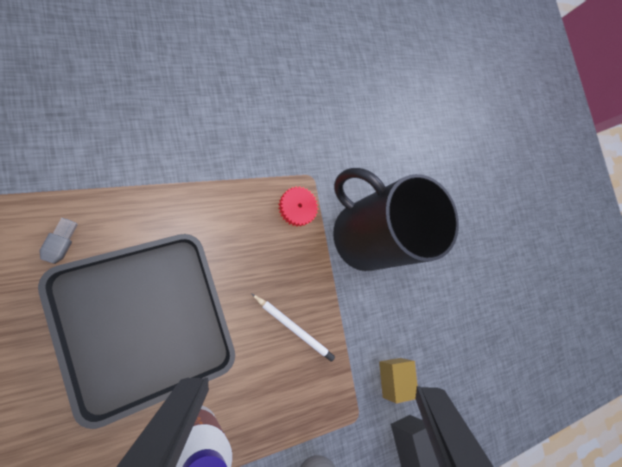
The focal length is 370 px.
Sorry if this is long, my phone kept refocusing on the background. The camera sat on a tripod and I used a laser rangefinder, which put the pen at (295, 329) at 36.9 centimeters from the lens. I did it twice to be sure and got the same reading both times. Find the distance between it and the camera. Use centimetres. 36.9 centimeters
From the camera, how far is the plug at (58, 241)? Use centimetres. 30.2 centimeters
